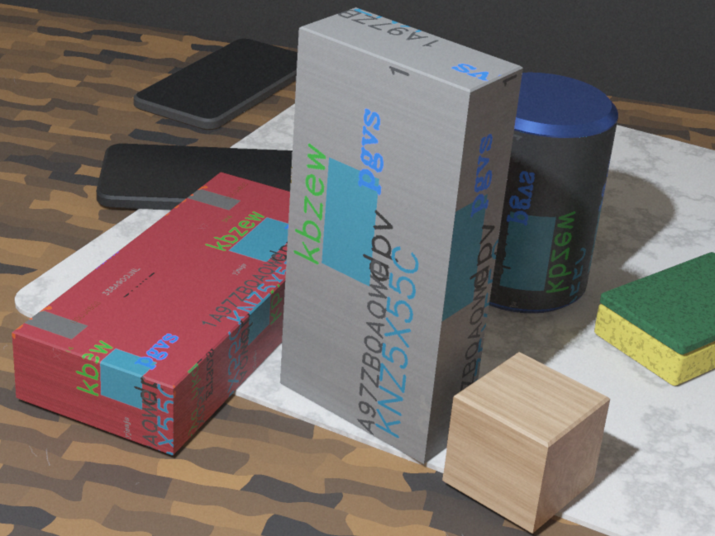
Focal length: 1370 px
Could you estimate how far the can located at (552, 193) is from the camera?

About 27 in

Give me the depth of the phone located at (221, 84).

About 37.1 in

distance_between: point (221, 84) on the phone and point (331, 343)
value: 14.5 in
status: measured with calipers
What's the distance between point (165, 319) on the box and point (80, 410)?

About 2.2 in

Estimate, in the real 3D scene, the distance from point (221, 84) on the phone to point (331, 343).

14.5 in

